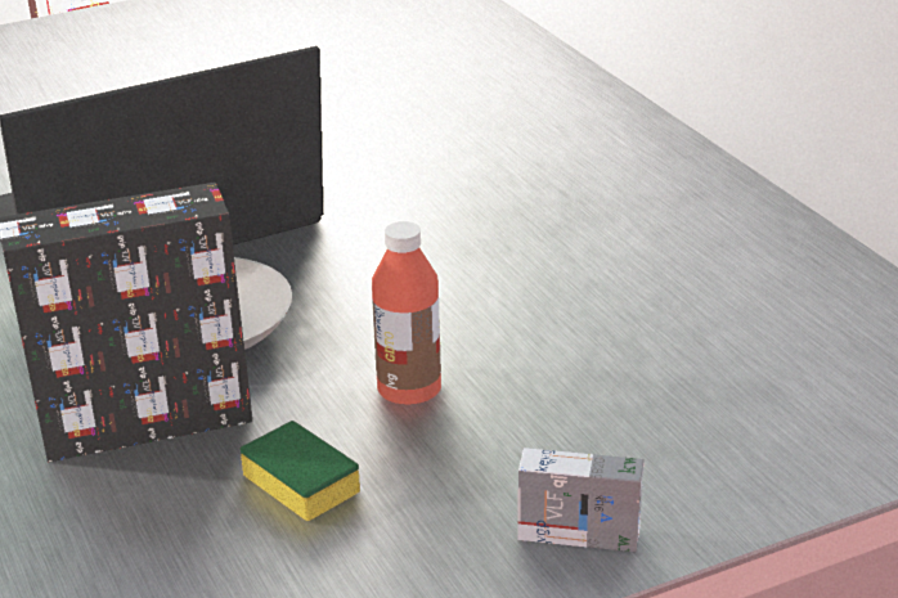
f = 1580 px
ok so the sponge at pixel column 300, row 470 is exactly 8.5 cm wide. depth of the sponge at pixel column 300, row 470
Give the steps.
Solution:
True size ≈ 8.5 cm (from the question)
Endpoints: (278, 500), (321, 439)
Apparent size = √((321 − 278)² + (500 − 439)²) = 75 px
Distance = focal length × true size / apparent size = 1580 × 8.5 / 75 = 179.1 cm
